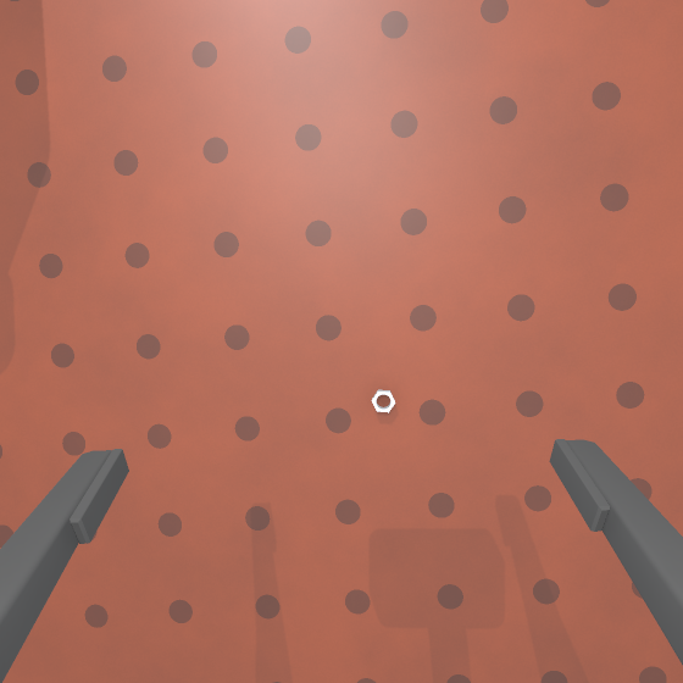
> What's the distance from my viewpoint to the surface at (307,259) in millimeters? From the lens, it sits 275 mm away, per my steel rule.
275 mm
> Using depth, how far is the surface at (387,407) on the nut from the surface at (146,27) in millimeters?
269 mm
